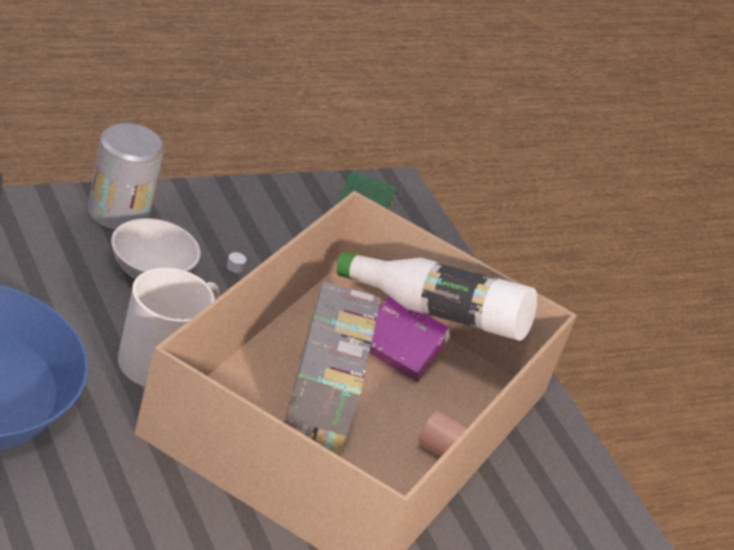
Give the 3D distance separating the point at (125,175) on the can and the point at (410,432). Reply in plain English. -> Going straight from the point at (125,175) on the can to the point at (410,432) covers 0.45 meters.
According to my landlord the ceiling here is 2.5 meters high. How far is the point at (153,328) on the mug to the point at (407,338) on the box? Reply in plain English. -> The vector from the point at (153,328) on the mug to the point at (407,338) on the box has a length of 0.31 meters.
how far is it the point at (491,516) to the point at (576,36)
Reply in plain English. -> Measured in 3D, the distance from the point at (491,516) to the point at (576,36) is 3.08 meters.
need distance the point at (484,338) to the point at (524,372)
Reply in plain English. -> From the point at (484,338) to the point at (524,372) it is 0.18 meters.
